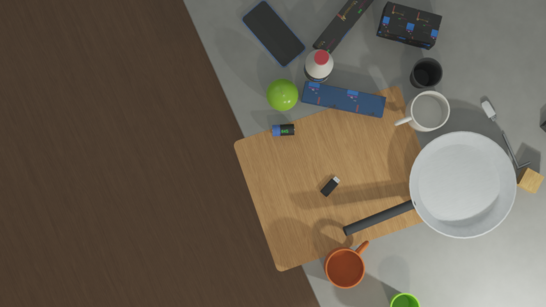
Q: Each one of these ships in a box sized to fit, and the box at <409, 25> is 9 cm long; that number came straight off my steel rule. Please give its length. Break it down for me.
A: True size = 9.0 cm (as stated)
No estimate is needed, so the answer is 9.0 cm.
